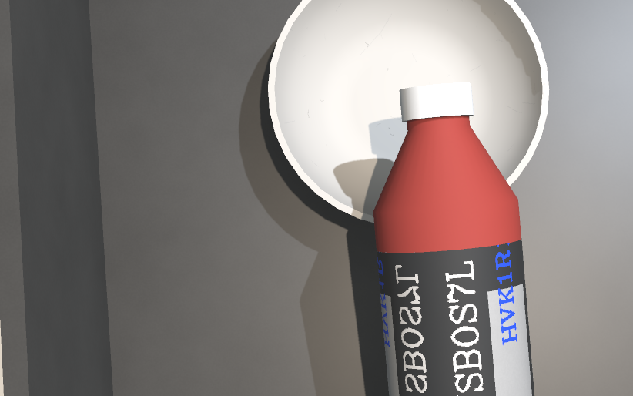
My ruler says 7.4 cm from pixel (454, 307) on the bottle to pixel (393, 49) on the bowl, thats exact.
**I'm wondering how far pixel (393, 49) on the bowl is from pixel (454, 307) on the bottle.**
7.4 cm

